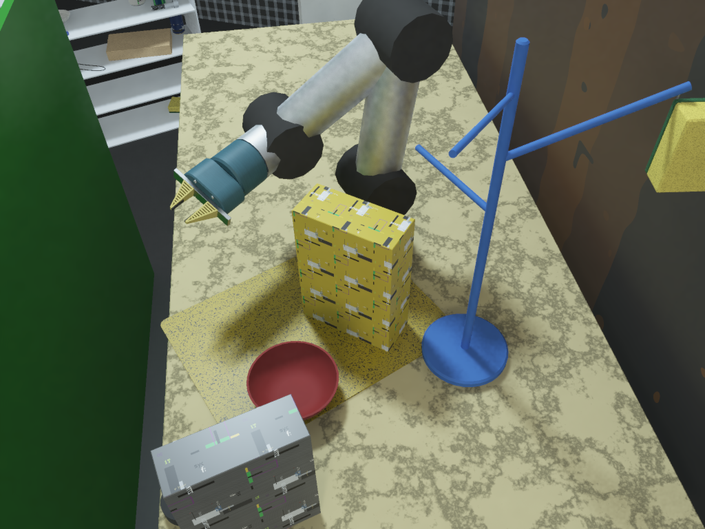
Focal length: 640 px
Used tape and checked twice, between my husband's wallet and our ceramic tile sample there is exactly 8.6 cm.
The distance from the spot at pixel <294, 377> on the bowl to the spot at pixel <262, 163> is 31.7 cm.
